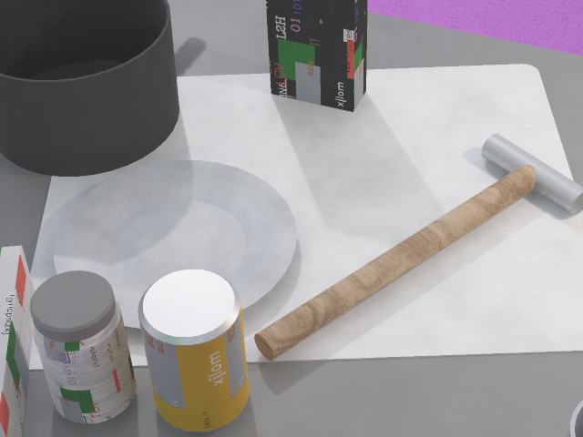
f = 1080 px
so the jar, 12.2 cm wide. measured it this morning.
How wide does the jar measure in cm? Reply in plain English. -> It's 12.2 cm.
